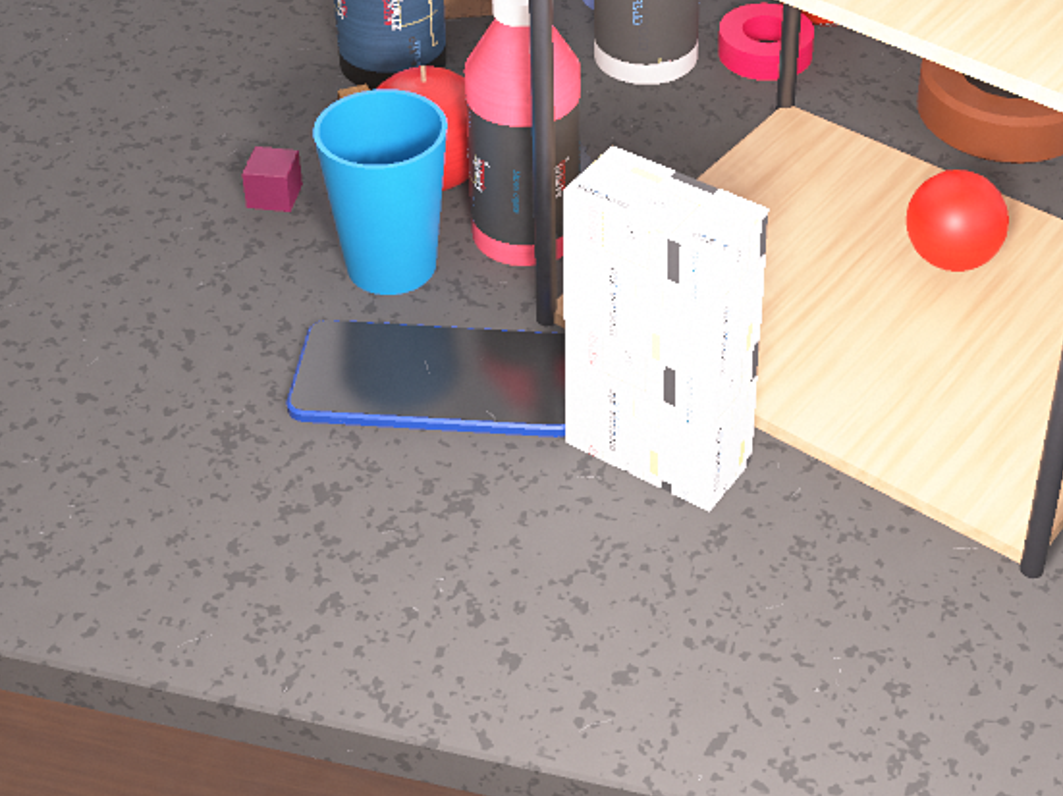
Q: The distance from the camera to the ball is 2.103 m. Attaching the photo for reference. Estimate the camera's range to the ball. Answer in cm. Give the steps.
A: Depth = 210.3 cm (from the question)
There's nothing to calculate: the depth is 210.3 cm.
